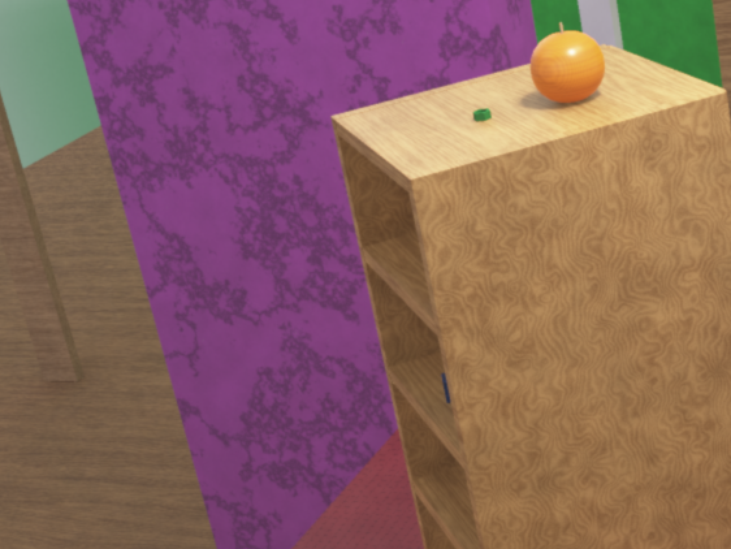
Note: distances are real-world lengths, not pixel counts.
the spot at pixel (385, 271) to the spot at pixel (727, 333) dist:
1.2 ft
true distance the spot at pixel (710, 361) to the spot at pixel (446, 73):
3.2 ft
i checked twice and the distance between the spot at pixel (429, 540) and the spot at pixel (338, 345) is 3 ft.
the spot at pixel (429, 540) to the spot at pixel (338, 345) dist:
3 ft
